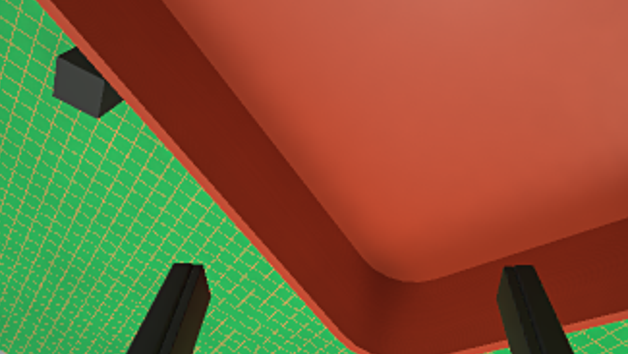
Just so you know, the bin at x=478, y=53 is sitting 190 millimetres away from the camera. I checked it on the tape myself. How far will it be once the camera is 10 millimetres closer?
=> 180 millimetres
